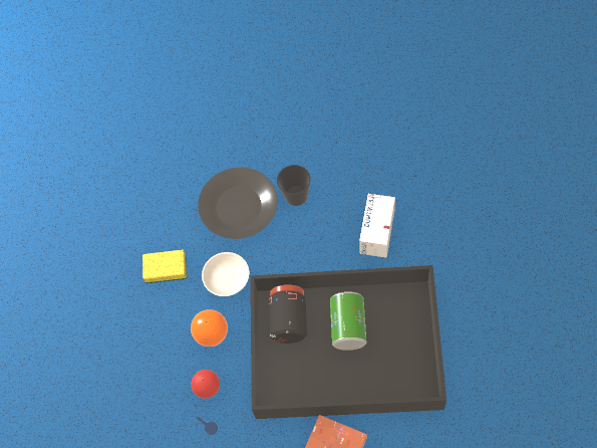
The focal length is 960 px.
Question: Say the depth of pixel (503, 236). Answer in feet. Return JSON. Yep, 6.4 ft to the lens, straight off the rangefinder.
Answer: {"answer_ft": 6.4}

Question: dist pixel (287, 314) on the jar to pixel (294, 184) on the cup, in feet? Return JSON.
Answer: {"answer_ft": 1.1}

